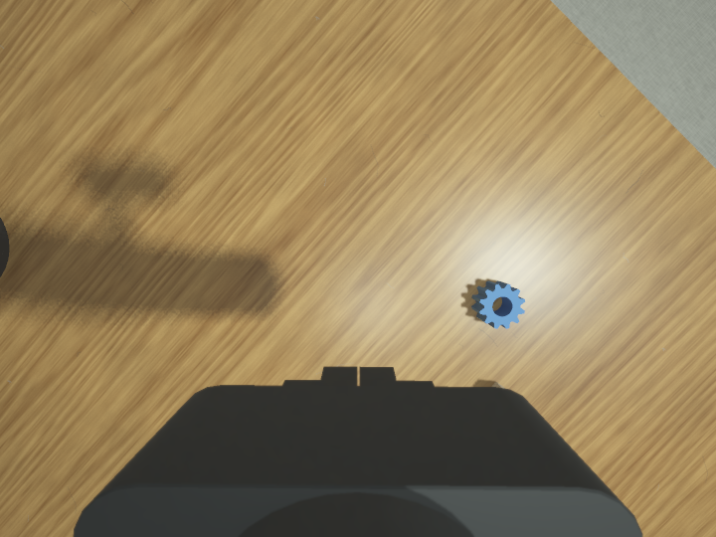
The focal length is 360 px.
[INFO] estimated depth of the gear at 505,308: 29 centimeters
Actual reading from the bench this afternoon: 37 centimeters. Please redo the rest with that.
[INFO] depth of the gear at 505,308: 37 centimeters
